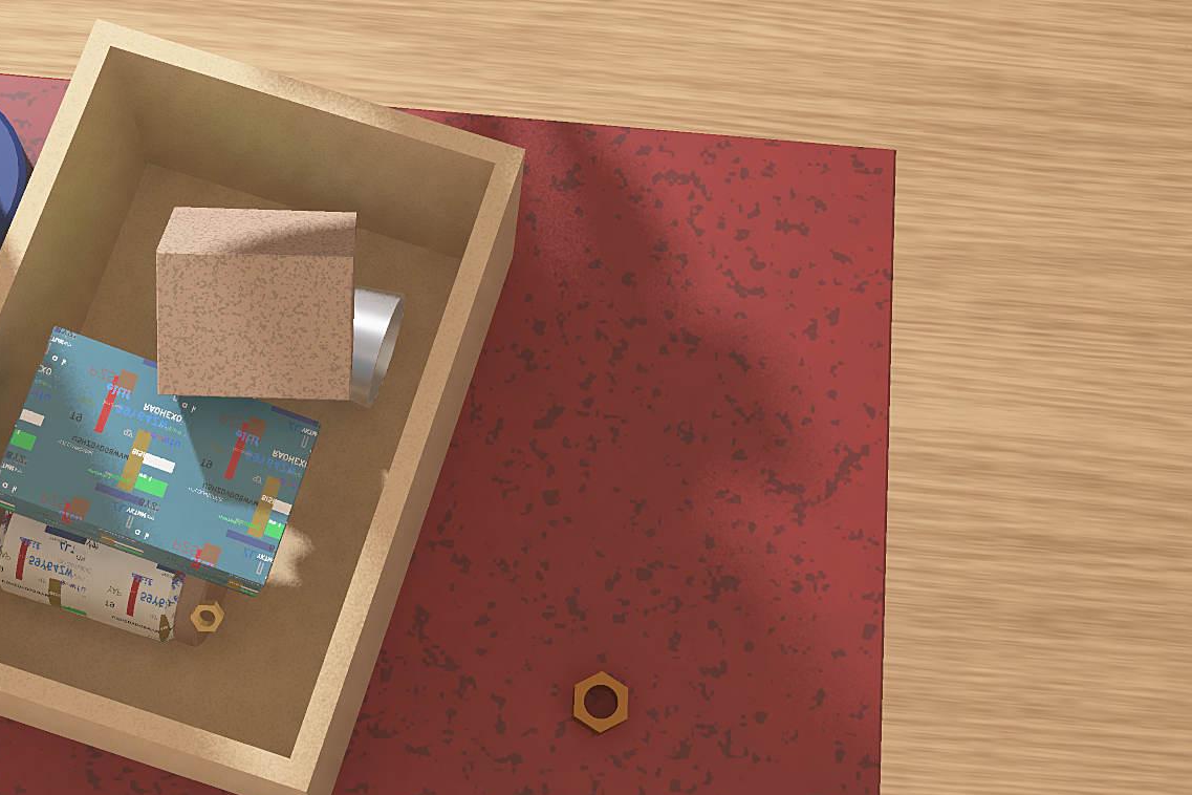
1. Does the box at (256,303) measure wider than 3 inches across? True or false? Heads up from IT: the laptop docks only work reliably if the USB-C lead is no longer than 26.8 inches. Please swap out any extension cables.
True.
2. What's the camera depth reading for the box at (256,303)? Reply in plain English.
Somewhere near 41.9 inches.
